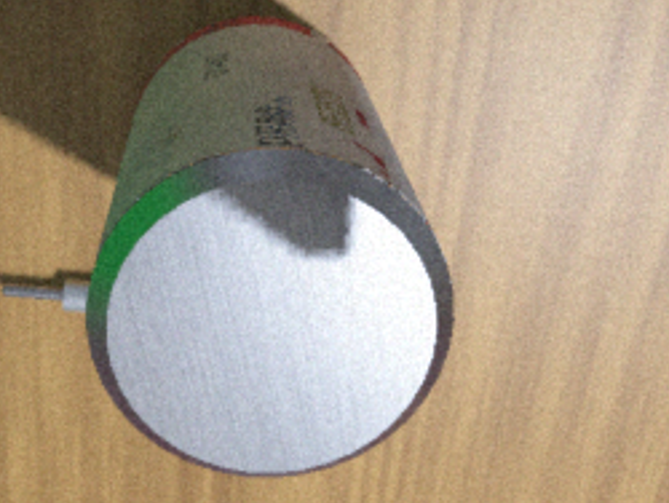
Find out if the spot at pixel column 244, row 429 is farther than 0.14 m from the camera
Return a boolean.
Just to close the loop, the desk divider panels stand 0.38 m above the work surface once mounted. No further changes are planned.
true
